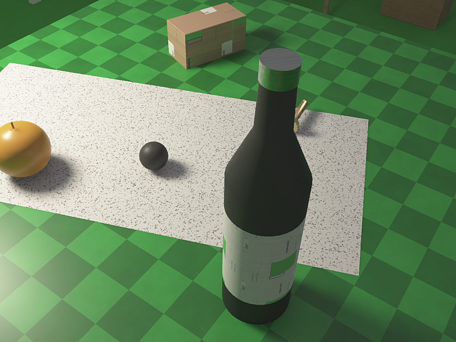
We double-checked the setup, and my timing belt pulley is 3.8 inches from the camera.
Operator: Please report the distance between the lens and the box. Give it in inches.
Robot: approximately 34 inches
